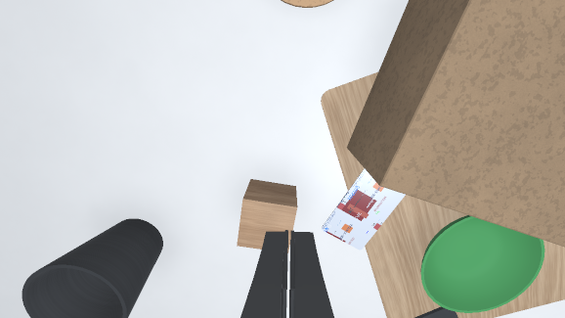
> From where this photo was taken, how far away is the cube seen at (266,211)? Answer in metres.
0.223 meters
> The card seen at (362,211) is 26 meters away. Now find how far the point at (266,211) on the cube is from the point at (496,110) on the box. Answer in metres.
0.173 meters
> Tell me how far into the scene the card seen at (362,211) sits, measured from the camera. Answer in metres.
Roughly 0.271 meters. The 26 meters figure must have the wrong number or unit.
